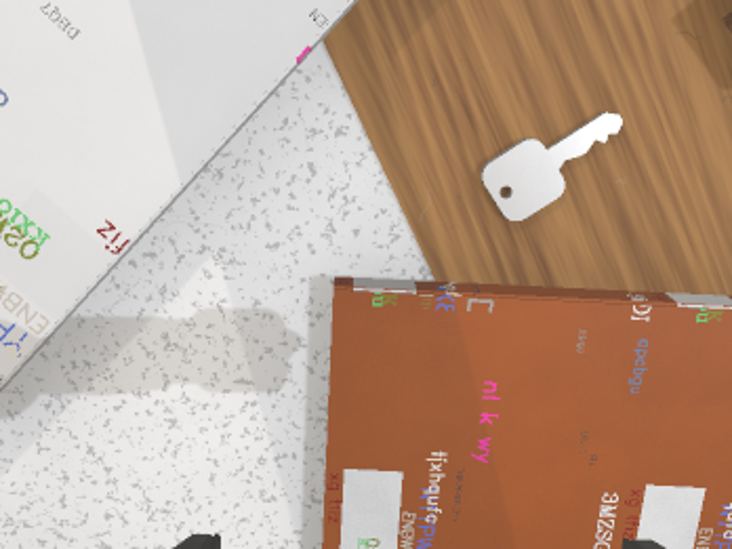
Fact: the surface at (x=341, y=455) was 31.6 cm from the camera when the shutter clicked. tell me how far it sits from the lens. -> 31.6 cm
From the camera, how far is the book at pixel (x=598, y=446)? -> 31.5 cm
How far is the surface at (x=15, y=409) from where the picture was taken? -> 32.7 cm
